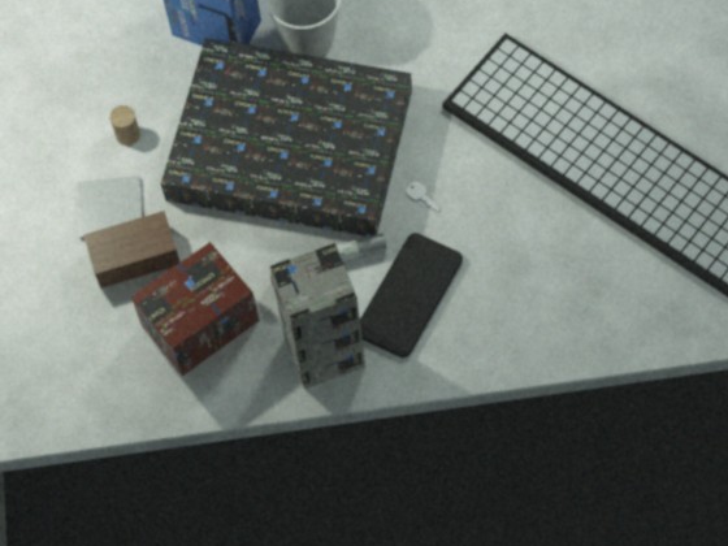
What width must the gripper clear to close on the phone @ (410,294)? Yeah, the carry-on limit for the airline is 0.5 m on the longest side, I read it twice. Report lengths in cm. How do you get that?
Depth ≈ 234.5 cm
Opposite edges: (383, 280), (435, 309)
Span in pixels = sqrt((435 - 383)^2 + (309 - 280)^2) = 60 px
Focal length ≈ 2000 px
True span = depth * span in pixels / focal length = 234.5 * 60 / 2000 = 7.0 cm
